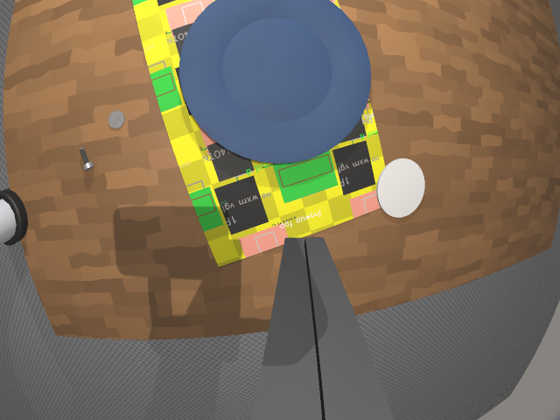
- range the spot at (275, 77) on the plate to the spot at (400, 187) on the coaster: 253 millimeters
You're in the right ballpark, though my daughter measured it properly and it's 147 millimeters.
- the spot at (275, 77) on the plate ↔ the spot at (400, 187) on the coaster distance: 147 millimeters
